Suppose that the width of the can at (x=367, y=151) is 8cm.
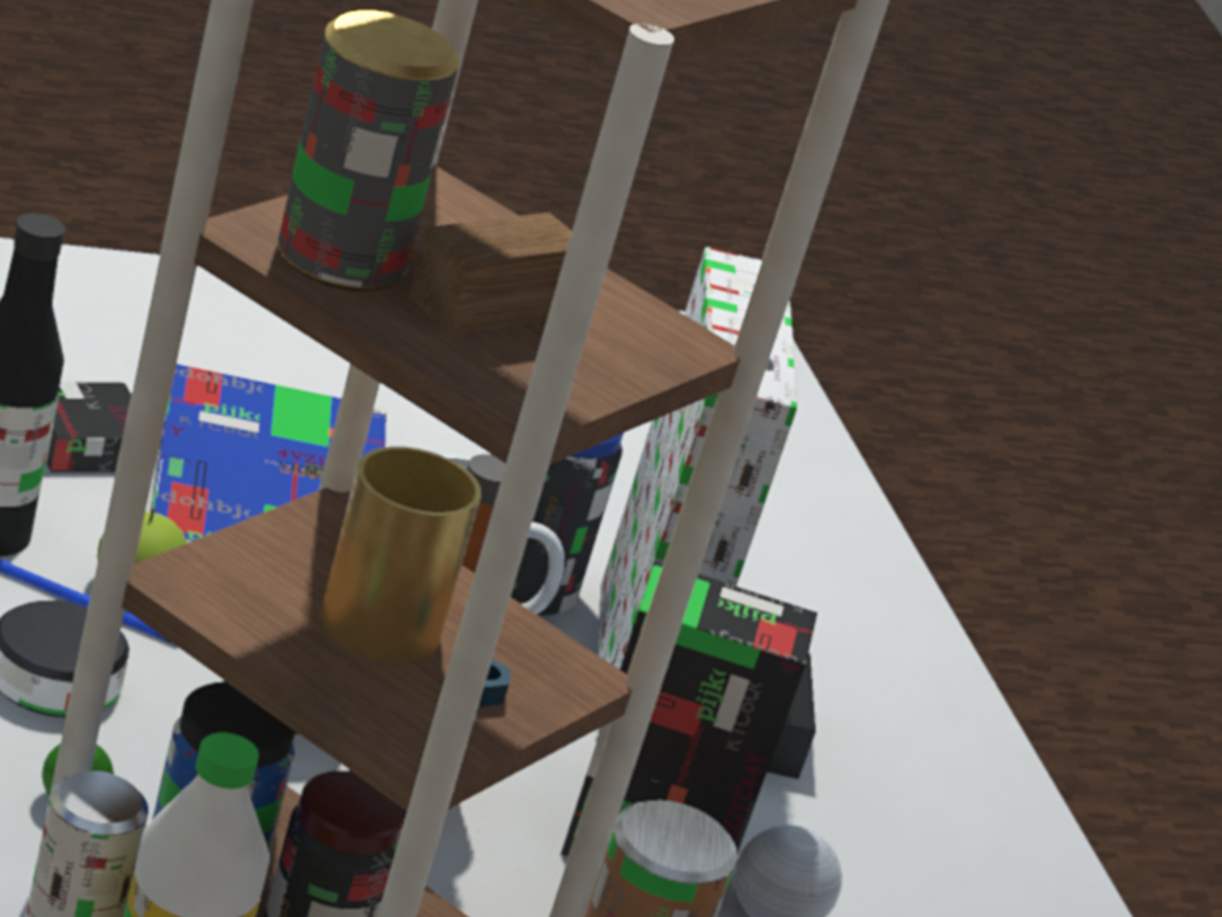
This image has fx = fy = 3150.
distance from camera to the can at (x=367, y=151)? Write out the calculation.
Actual span = 8.0 cm (given)
Endpoints: (300, 135), (431, 168)
Span in pixels = sqrt((431 - 300)**2 + (168 - 135)**2) = 135 px
Depth = focal length * actual span / span in pixels = 3150 * 8.0 / 135 = 186.7 cm
